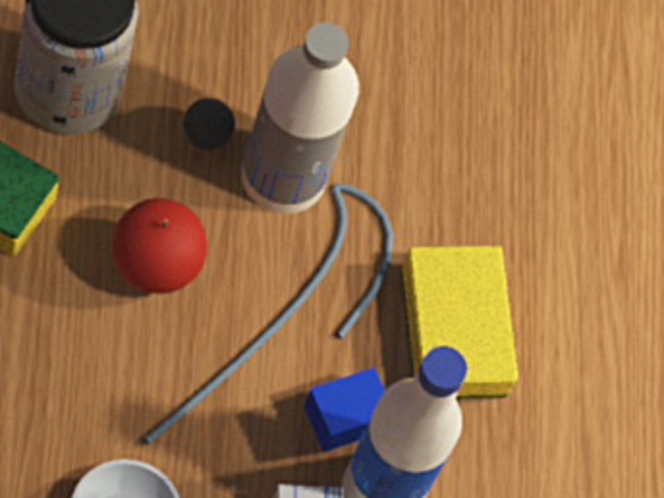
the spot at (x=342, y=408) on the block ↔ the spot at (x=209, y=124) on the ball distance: 0.24 metres.
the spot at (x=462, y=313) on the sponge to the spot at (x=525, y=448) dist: 0.11 metres.
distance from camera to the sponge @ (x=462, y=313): 2.16 metres.
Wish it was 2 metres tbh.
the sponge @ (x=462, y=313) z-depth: 2.16 metres.
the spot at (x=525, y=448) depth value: 2.17 metres.
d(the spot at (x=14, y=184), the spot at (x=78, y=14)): 0.14 metres.
